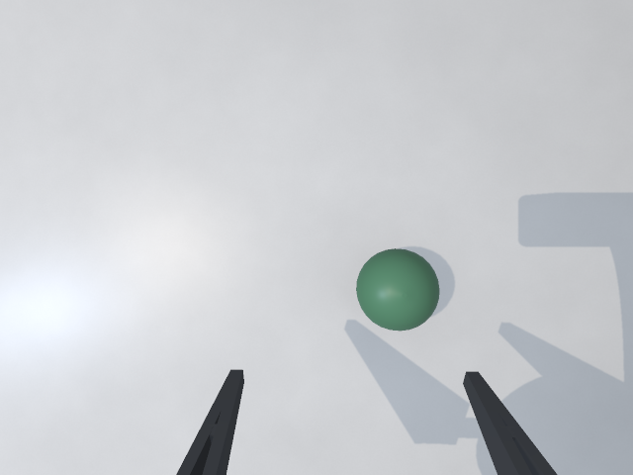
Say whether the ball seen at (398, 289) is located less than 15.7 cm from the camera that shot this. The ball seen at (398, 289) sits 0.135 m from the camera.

yes

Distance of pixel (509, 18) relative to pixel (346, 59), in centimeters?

7.4 cm

